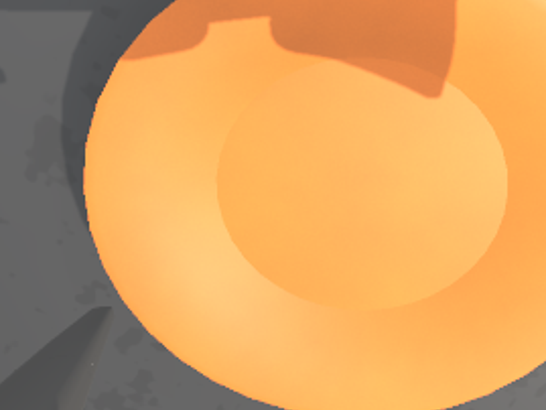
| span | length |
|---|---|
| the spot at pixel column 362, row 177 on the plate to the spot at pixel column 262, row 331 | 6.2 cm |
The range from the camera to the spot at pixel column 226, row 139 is 21.3 cm.
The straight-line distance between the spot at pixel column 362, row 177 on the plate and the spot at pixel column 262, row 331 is 6.2 cm.
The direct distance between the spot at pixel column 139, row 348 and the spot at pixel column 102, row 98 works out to 10.3 cm.
